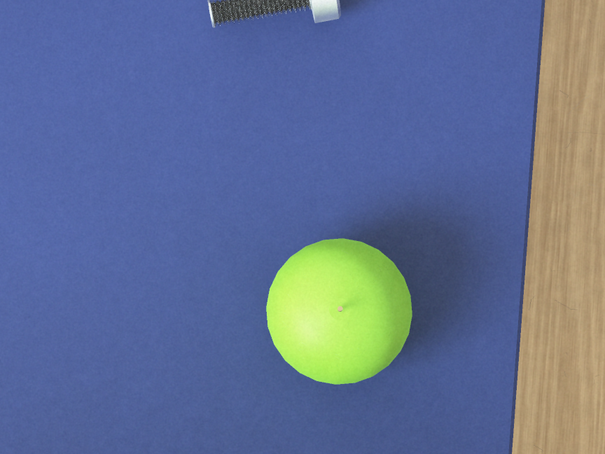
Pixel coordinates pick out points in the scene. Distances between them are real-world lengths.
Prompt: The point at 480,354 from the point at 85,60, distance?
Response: Roughly 0.263m

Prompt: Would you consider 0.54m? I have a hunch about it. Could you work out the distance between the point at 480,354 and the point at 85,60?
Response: Roughly 0.263m

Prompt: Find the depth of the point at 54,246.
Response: Roughly 1.015m

